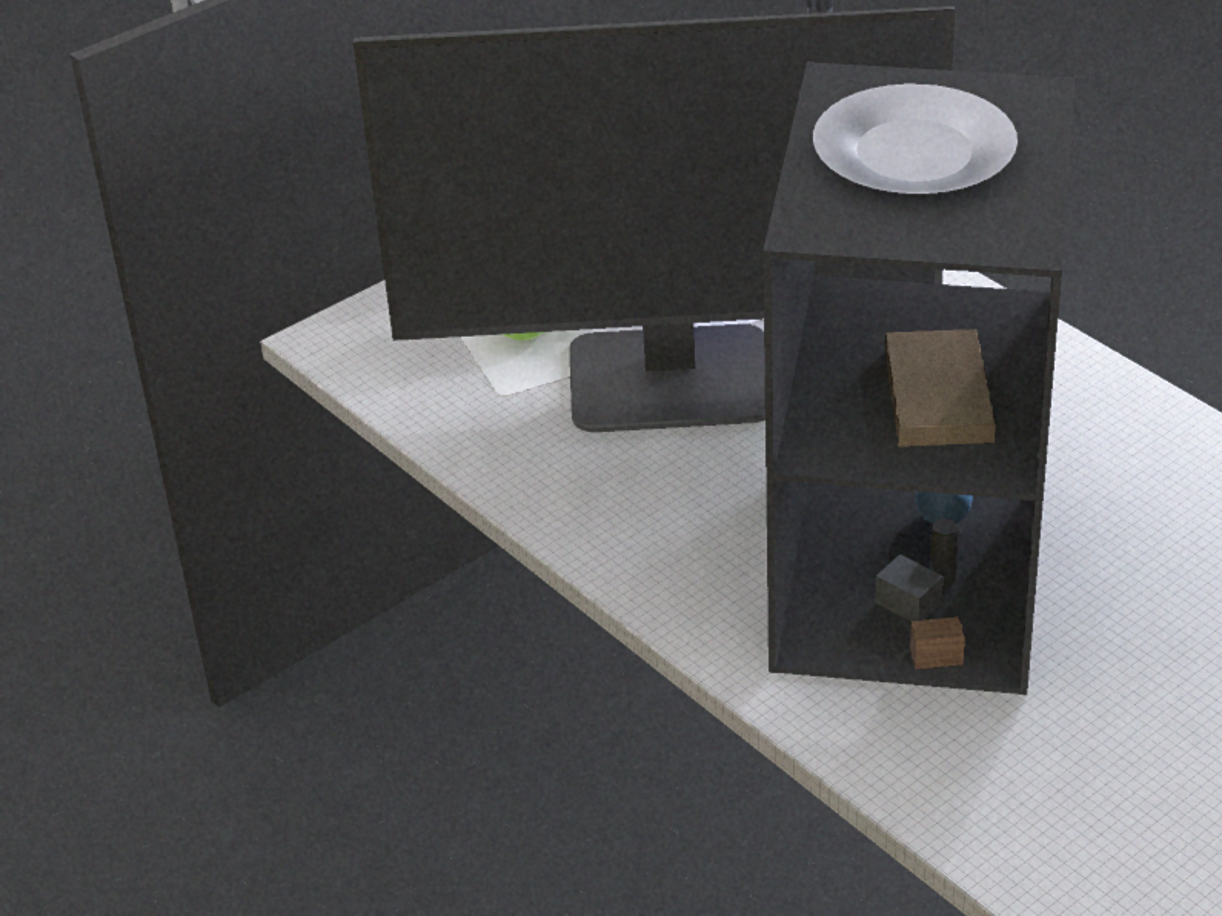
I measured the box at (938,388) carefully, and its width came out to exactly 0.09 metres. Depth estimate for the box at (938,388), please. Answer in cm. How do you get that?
Actual size = 9.0 cm, as given
Edge pixels: (890, 389), (987, 385)
Apparent size = sqrt((987 - 890)^2 + (389 - 385)^2) = 97 px
Focal length ≈ 2420 px
Distance = focal length * actual size / apparent size = 2420 * 9.0 / 97 = 224.5 cm
